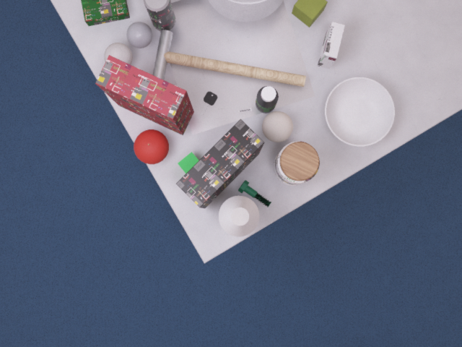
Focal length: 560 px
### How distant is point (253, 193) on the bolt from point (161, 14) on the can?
About 16.5 inches, straight-line.

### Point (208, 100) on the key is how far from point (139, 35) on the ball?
It comes to 8 inches.

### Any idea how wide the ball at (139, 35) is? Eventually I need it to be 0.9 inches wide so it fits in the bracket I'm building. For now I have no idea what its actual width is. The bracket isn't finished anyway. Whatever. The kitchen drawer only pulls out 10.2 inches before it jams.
The ball at (139, 35): about 2.2 inches.

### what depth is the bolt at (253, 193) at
It's about 47.4 inches away.

